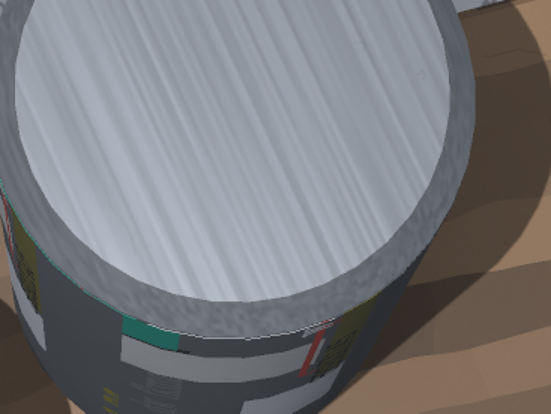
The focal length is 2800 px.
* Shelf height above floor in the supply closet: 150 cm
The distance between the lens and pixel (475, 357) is 49.1 cm.
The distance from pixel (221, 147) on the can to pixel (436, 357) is 13 cm.
